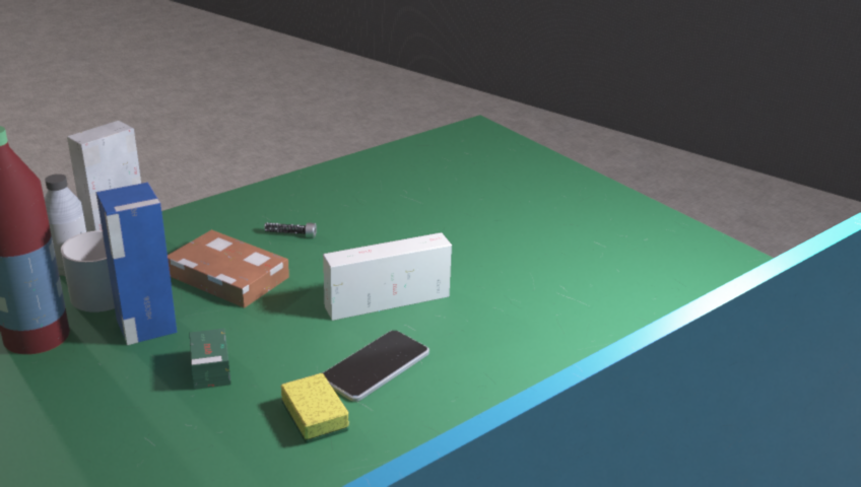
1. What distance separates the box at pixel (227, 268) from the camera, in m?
about 1.46 m
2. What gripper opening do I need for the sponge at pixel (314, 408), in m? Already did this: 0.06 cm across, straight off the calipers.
0.06 cm can't be right. It looks like about 0.06 m.
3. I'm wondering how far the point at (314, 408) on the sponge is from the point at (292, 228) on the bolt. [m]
about 0.47 m
